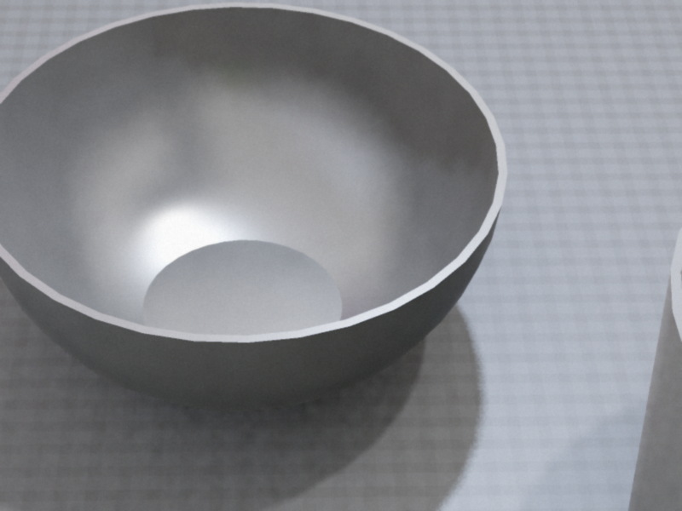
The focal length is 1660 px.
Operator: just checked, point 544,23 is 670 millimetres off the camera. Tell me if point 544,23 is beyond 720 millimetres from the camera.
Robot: No
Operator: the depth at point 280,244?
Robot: 562 millimetres
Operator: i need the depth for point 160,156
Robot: 565 millimetres
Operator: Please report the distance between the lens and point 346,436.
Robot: 504 millimetres
